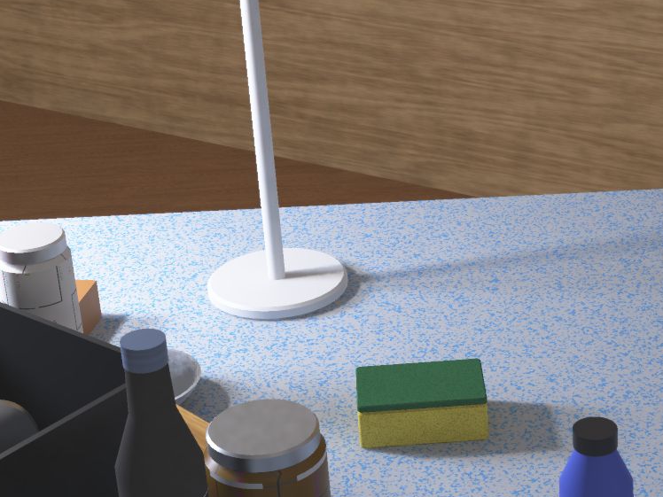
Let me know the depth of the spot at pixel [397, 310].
roughly 165.5 cm
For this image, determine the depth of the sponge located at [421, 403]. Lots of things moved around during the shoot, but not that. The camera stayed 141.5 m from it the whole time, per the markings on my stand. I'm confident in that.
That 141.5 m doesn't fit this picture. I'd estimate 141.5 cm.
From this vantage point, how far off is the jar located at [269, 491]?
roughly 123.5 cm
